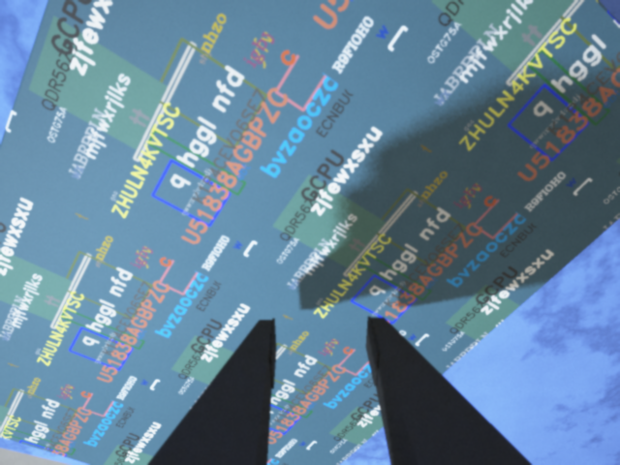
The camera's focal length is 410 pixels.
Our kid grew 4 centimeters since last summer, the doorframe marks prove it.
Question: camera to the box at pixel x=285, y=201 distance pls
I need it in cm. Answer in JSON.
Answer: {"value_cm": 12.8}

